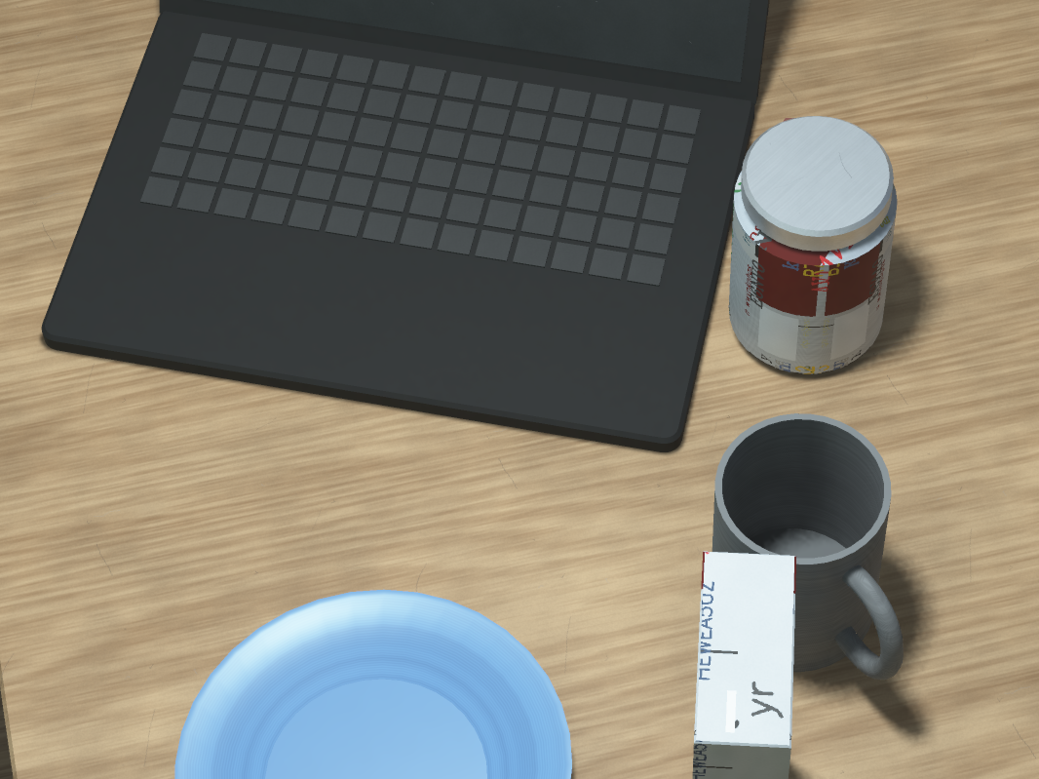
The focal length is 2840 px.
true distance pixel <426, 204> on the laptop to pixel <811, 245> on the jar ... 8.9 inches.
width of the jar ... 2.9 inches.
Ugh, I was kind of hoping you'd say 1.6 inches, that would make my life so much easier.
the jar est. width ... 2.9 inches.
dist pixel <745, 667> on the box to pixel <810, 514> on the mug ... 9 inches.
